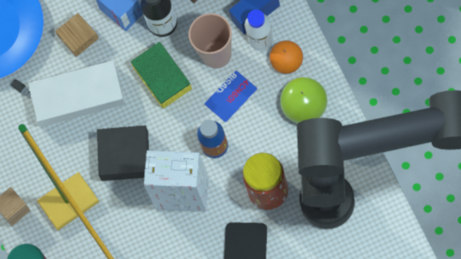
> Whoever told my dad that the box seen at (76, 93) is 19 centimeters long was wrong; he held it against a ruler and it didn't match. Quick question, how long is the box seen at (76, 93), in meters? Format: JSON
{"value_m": 0.16}
